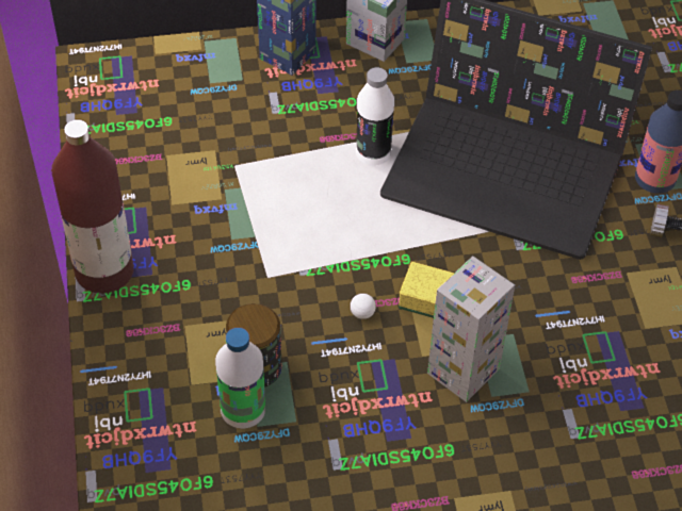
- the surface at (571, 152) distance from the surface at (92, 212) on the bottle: 78cm.
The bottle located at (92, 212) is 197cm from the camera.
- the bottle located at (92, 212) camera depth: 197cm.
